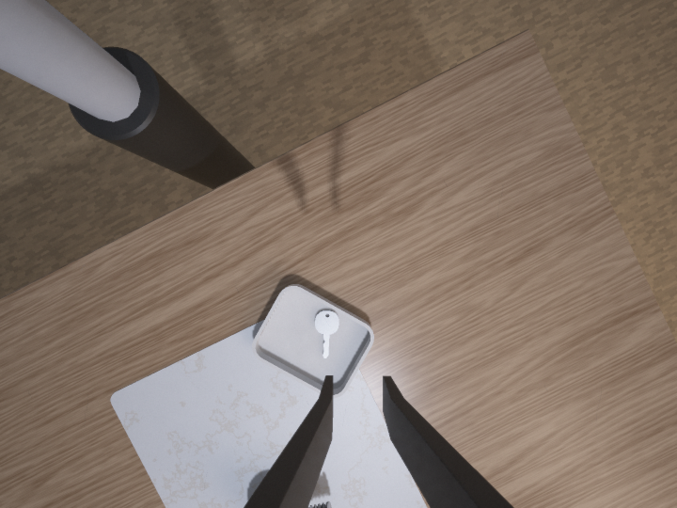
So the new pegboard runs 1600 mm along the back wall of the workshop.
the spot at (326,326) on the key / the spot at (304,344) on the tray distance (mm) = 31
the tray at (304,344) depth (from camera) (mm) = 312
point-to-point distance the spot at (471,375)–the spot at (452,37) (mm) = 1321
